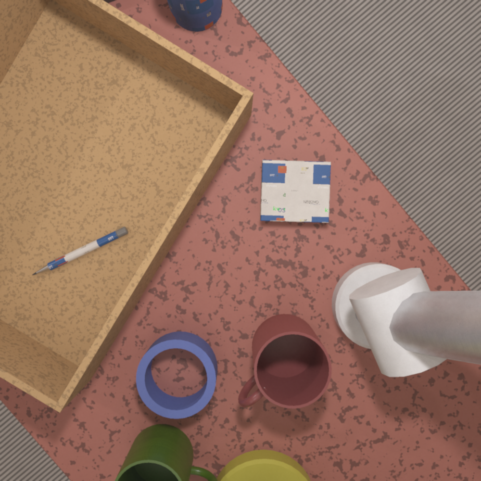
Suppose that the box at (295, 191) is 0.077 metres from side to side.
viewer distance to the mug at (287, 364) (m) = 0.629
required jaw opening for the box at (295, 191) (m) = 0.077
